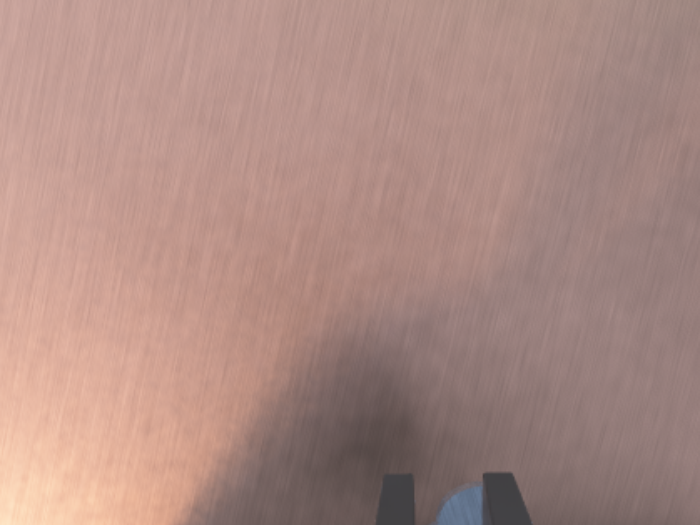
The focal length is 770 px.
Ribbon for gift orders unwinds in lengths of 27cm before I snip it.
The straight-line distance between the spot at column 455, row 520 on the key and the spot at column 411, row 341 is 4.9cm.
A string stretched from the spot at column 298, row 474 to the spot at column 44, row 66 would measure 11.5cm.
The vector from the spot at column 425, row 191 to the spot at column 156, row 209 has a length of 6.5cm.
